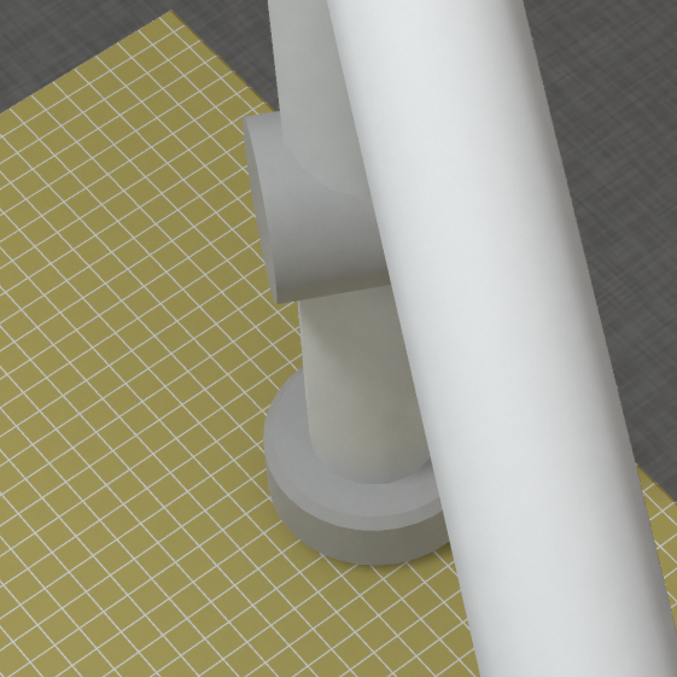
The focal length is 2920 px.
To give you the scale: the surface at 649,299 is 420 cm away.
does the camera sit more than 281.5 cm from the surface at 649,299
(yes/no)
yes
